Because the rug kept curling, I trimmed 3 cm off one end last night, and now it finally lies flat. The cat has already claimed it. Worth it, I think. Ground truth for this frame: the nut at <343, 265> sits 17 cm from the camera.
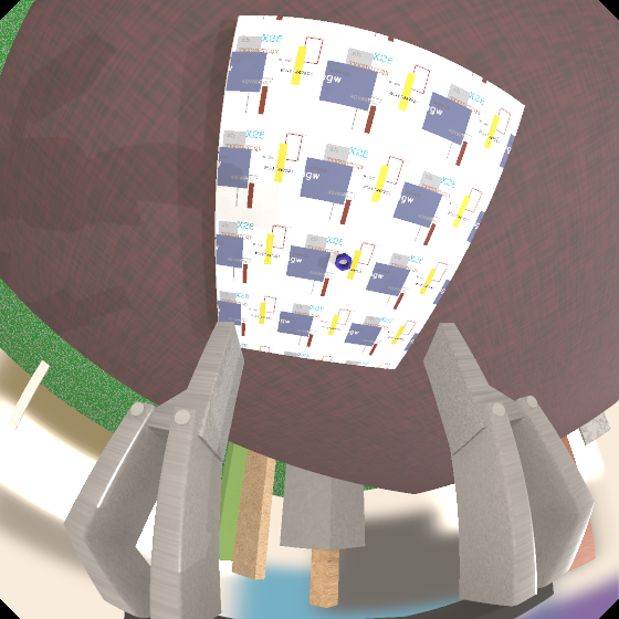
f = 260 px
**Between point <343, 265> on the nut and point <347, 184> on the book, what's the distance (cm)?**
5 cm.

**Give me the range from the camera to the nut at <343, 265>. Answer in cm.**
17 cm.

